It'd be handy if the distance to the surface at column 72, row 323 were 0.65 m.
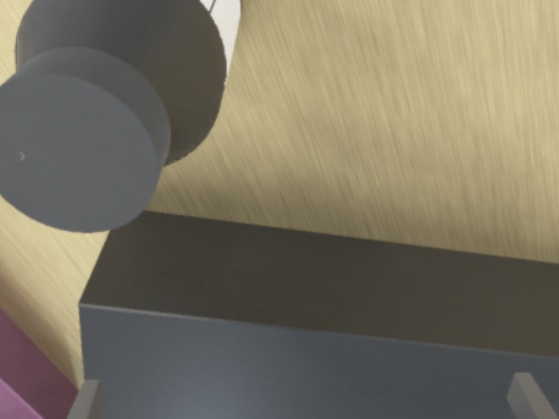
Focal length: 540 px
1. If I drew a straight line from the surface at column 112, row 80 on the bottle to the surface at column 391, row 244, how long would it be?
0.18 m
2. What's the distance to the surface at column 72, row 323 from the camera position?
0.28 m
